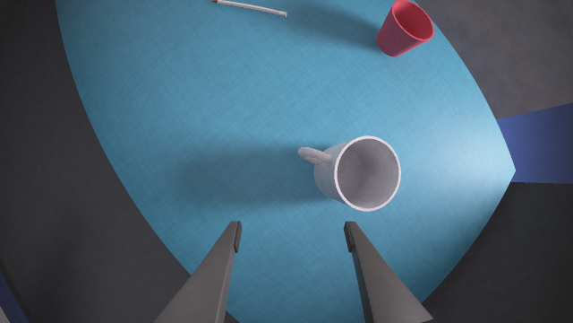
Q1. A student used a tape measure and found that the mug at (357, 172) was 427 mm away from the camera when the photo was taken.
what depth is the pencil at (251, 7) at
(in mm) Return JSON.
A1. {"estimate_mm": 418}

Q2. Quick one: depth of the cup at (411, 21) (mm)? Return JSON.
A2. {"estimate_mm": 387}

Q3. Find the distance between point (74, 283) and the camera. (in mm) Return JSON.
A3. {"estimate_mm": 153}

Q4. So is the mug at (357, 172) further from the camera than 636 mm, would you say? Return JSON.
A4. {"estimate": false}

